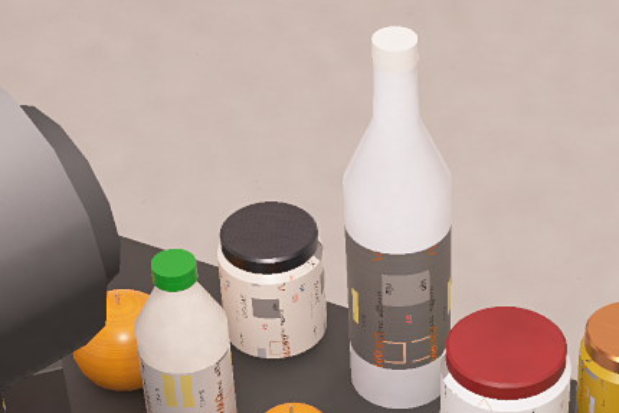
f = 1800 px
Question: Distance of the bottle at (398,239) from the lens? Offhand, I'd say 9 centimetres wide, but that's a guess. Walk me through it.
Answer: Physical size ≈ 7.4 cm
Edges: (344, 217), (451, 217)
Size in pixels = 451 − 344 = 107 px
Distance = focal length × physical size / size in pixels = 1800 × 7.4 / 107 = 124.5 cm
